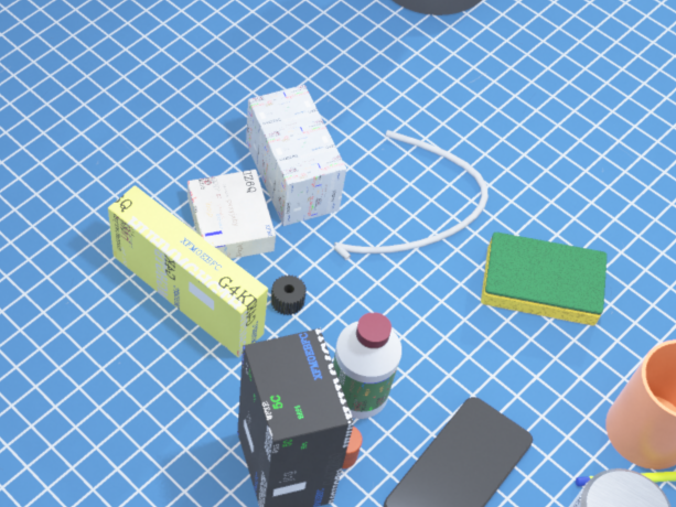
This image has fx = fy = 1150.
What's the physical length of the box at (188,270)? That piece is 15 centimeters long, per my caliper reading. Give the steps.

True size = 15.0 cm, as given
No estimate is needed, so the answer is 15.0 cm.
